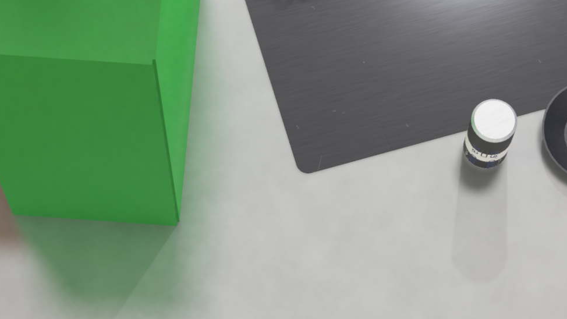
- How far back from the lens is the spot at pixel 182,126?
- Roughly 2.64 meters
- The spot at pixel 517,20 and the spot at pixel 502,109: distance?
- Roughly 0.23 meters
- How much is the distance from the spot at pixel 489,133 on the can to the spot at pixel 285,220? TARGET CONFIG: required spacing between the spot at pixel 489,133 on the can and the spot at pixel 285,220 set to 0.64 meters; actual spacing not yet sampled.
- Roughly 0.33 meters
